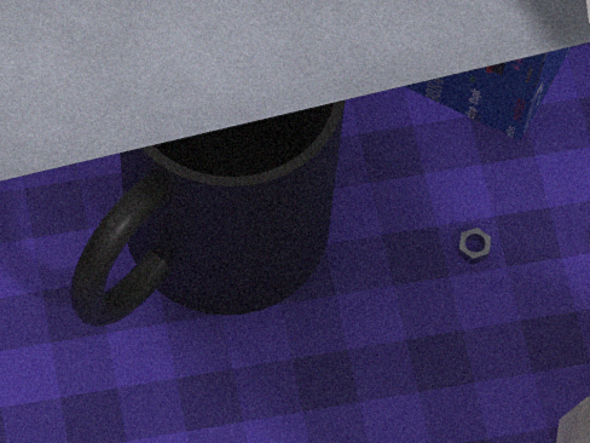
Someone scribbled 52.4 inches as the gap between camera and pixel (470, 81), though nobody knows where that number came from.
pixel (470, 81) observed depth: 30.6 inches
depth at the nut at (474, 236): 30.6 inches
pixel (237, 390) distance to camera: 29.7 inches
